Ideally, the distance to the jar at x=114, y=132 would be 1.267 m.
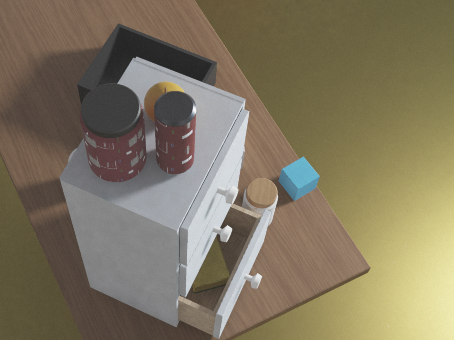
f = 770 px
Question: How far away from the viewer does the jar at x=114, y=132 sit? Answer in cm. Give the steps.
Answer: Actual size ≈ 7.9 cm
Endpoints: (83, 134), (144, 130)
Size in the image = √((144 - 83)² + (134 - 130)²) = 61 px
Distance = focal length × actual size / size in the image = 770 × 7.9 / 61 = 99.7 cm
